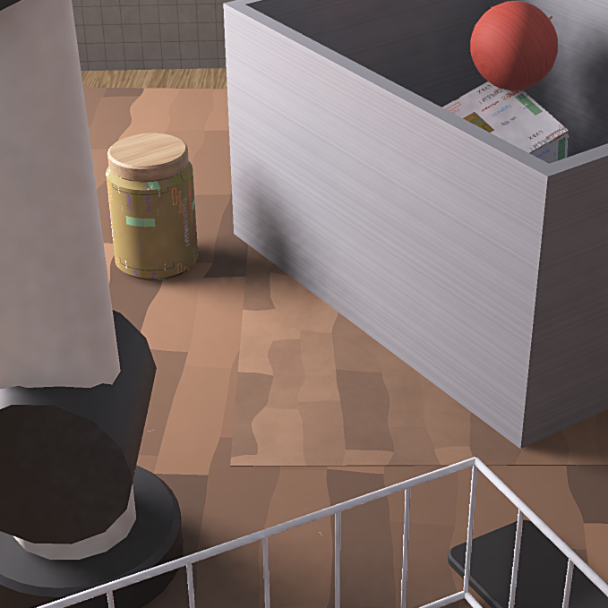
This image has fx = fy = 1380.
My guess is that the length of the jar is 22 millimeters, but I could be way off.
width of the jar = 73 millimeters
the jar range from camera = 1174 millimeters
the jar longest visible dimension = 127 millimeters
